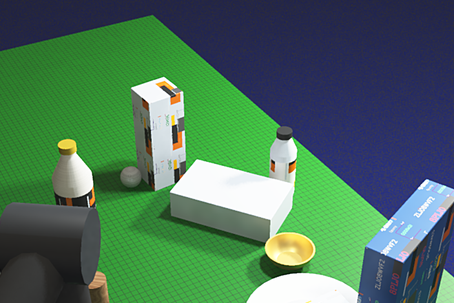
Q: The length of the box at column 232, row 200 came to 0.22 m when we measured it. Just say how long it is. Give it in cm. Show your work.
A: Actual size ~ 22.0 cm (your figure)
There's nothing to calculate: the length is 22.0 cm.
